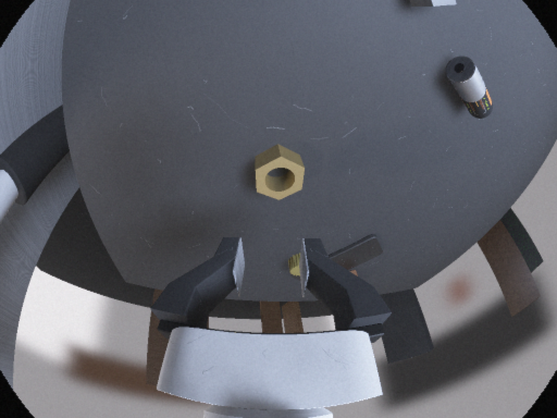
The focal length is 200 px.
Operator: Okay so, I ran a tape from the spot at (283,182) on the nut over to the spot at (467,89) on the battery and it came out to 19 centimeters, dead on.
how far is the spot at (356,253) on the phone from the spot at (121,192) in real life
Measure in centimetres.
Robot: 32.3 centimeters.
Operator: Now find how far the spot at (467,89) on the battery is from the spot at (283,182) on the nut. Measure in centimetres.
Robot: 19 centimeters.
